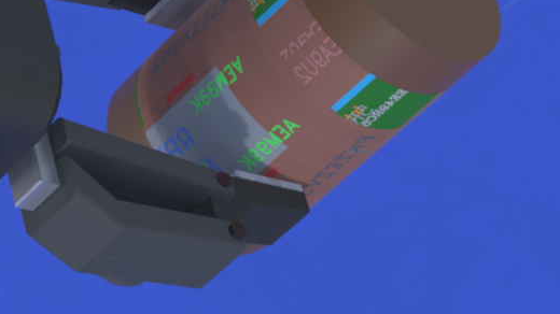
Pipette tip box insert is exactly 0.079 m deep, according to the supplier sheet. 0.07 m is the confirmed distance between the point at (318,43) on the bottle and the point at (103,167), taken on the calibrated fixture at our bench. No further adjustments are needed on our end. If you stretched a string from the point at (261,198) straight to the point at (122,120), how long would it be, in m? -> 0.058 m.
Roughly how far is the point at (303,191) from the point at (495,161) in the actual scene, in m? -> 0.2 m.
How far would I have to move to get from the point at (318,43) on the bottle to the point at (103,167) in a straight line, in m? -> 0.07 m.
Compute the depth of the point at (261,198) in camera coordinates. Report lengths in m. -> 0.703 m.
